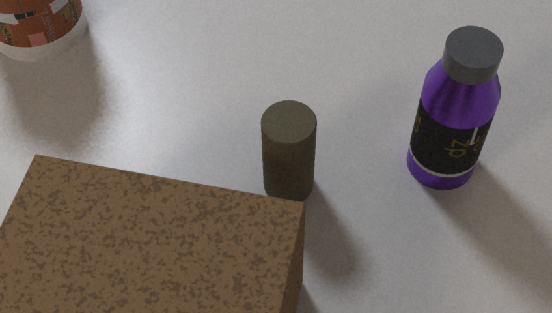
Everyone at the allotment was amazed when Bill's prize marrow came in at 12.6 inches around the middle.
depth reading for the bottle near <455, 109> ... 16 inches
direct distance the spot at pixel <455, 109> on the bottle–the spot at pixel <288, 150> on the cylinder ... 3.7 inches
